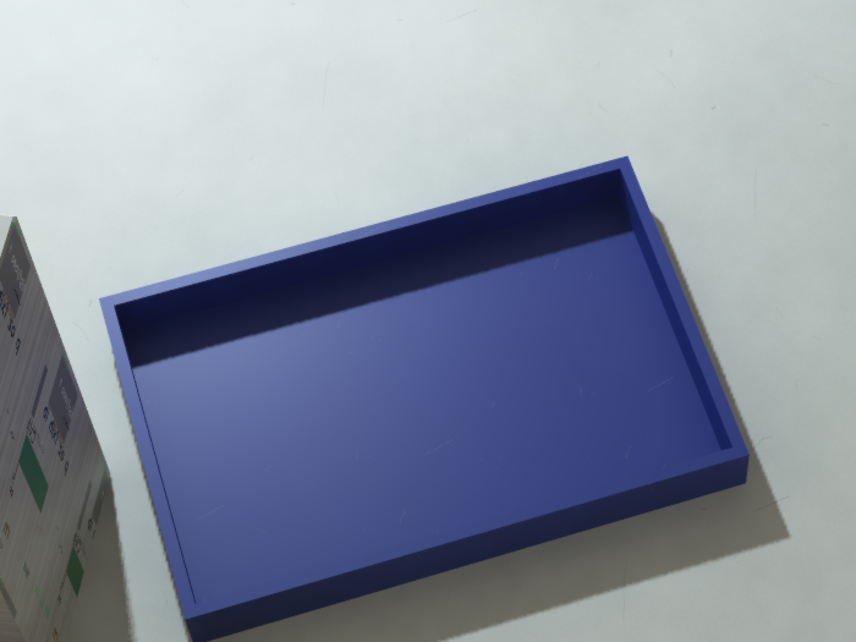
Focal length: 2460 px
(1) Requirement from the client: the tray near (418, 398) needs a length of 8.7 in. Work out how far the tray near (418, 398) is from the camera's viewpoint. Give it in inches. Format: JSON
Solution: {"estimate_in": 35.6}
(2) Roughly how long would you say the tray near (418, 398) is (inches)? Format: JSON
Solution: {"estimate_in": 8}
